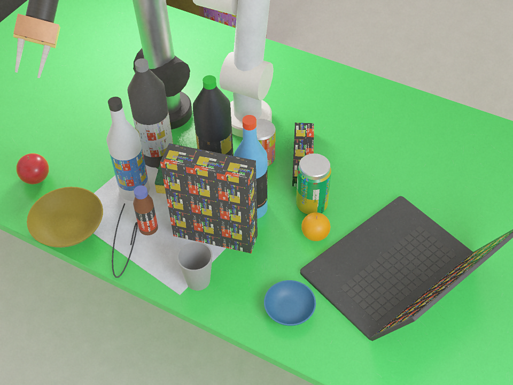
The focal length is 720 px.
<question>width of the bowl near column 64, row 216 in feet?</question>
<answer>0.6 ft.</answer>
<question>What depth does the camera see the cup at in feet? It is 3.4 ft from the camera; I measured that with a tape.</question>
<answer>3.4 ft.</answer>
